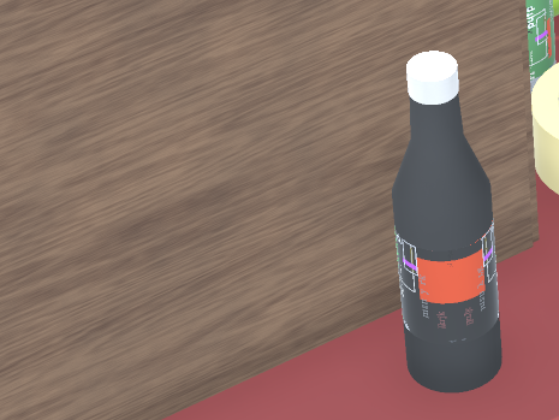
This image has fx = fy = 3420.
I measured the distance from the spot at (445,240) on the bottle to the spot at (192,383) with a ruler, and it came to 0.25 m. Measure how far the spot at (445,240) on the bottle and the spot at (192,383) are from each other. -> 0.25 m
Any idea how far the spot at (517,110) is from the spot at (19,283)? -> 0.45 m
